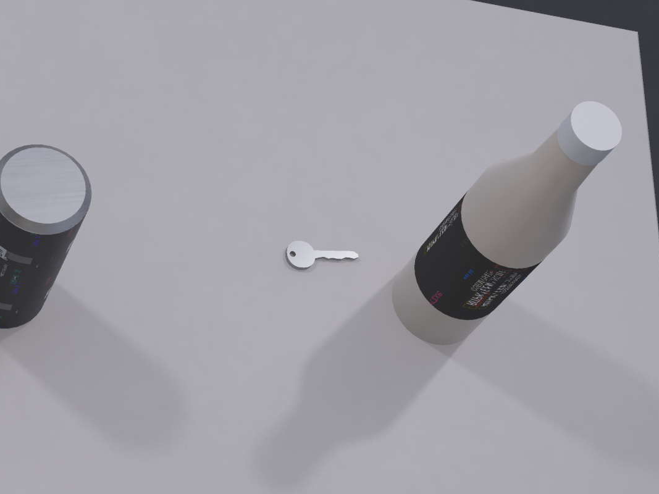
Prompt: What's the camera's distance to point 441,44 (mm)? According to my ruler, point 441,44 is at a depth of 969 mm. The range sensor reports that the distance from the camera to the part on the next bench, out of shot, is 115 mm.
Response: 969 mm.

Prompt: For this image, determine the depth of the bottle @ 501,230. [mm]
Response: 794 mm.

